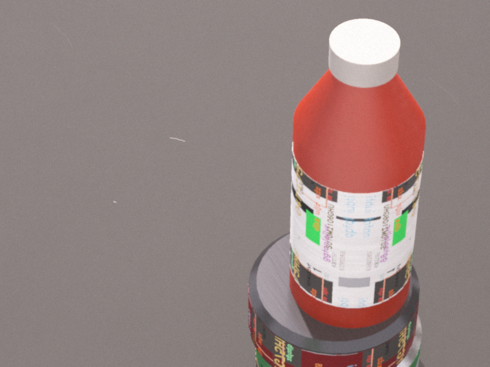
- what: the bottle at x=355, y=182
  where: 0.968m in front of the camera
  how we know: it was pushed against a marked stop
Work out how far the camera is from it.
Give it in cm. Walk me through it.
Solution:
Distance from the camera ≈ 96.8 cm (given)
Answer: 96.8 cm
